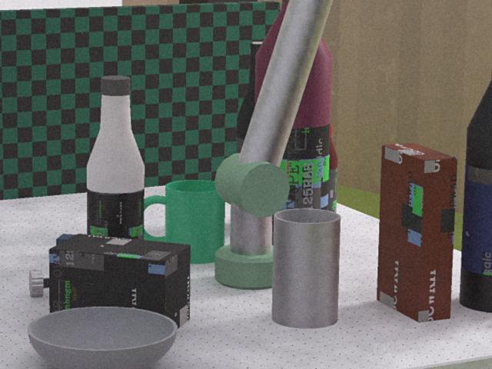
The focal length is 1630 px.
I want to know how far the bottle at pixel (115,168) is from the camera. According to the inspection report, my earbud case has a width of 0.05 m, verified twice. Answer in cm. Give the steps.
True span ≈ 5.3 cm
Opposite edges: (90, 157), (141, 157)
Span in the image = 141 − 90 = 51 px
Distance = focal length × true span ÷ span in the image = 1630 × 5.3 ÷ 51 = 169.4 cm
